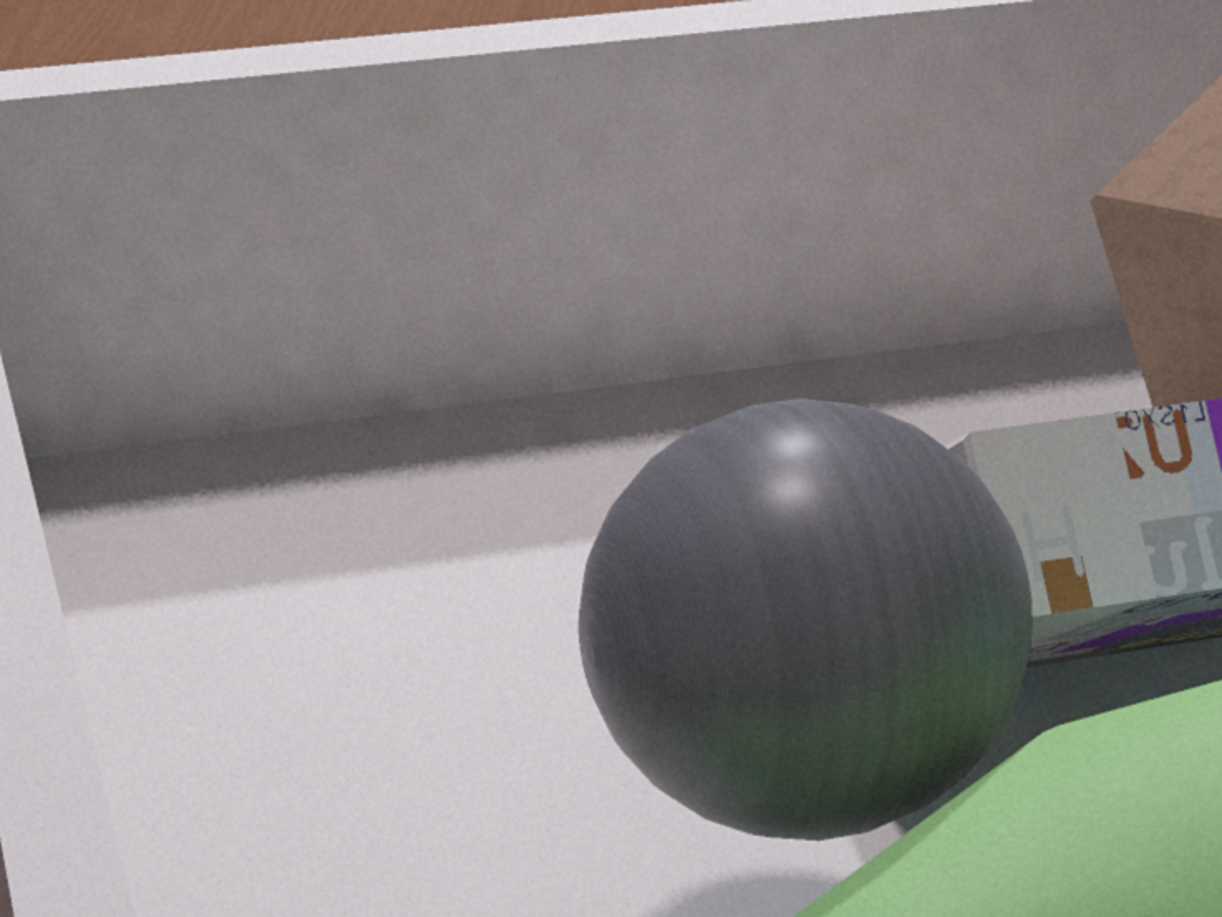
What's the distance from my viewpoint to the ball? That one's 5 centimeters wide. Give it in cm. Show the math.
Physical span = 5.0 cm (given)
Endpoints: (601, 712), (1010, 526)
Span in pixels = sqrt((1010 - 601)^2 + (712 - 526)^2) = 449 px
Focal length: about 2190 px
Depth = focal length * physical span / span in pixels = 2190 * 5.0 / 449 = 24.4 cm
